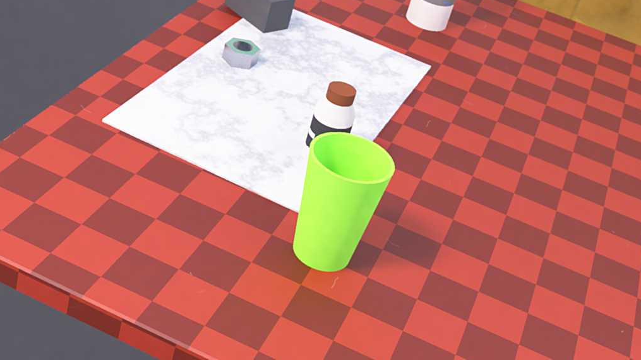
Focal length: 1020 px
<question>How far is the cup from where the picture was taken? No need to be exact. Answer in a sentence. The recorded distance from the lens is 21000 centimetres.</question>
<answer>That 21000 centimetres doesn't fit this picture. I'd estimate 89 centimetres.</answer>
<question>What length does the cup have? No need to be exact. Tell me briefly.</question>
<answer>About 13 centimetres.</answer>
